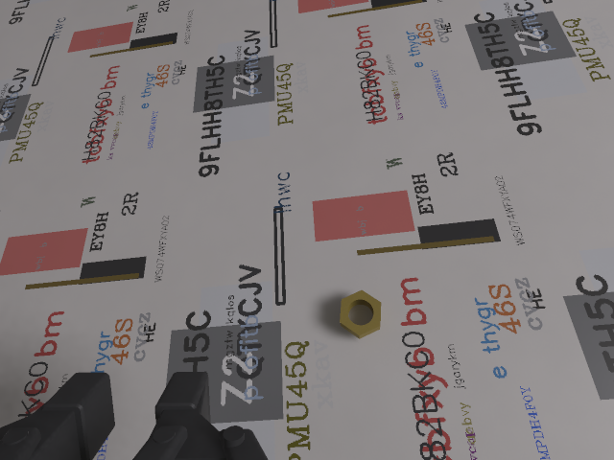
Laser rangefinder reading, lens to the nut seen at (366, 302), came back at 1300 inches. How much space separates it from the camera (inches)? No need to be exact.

1300 inches can't be right. It looks like about 7 inches.

